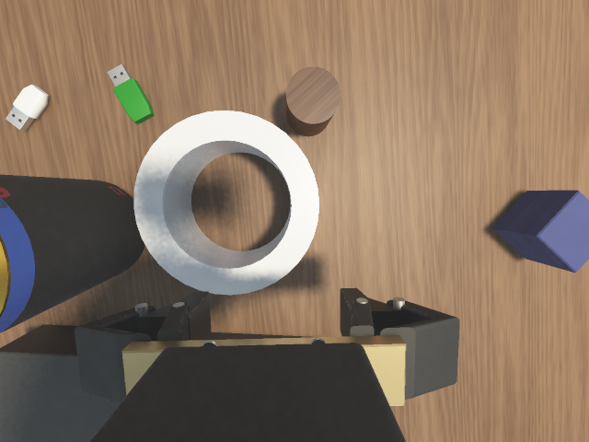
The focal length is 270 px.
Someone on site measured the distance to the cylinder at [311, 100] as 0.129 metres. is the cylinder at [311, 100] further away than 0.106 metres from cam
Yes.
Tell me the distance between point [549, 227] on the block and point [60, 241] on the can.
It comes to 0.222 metres.
